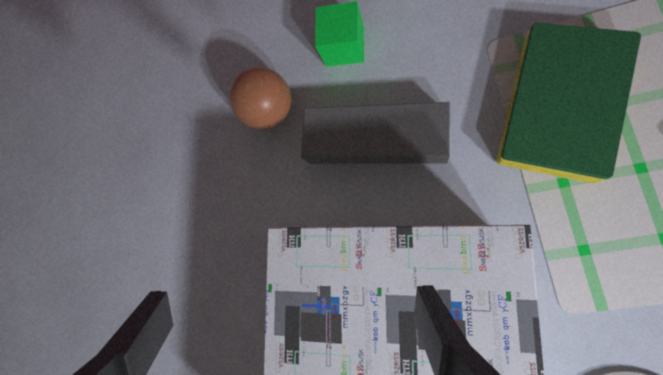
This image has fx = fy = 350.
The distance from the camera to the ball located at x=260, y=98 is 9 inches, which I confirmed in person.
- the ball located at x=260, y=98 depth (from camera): 9 inches
